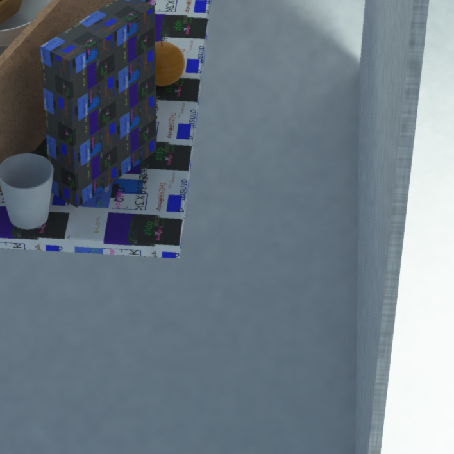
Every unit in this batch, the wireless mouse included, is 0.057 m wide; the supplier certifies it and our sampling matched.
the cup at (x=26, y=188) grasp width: 0.07 m
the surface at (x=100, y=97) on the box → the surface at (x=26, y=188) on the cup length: 0.17 m
